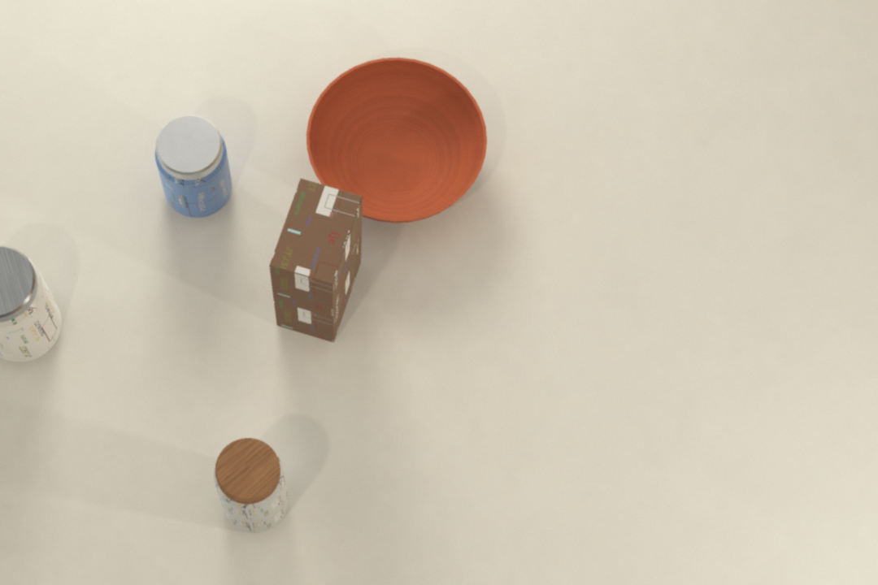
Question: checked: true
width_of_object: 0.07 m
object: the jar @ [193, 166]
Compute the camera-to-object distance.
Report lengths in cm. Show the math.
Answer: Actual size = 7.0 cm (given)
Opposite edges: (160, 174), (227, 157)
Size in the image = sqrt((227 - 160)^2 + (174 - 157)^2) = 69 px
Focal length: about 1570 px
Depth = focal length * actual size / size in the image = 1570 * 7.0 / 69 = 159.3 cm
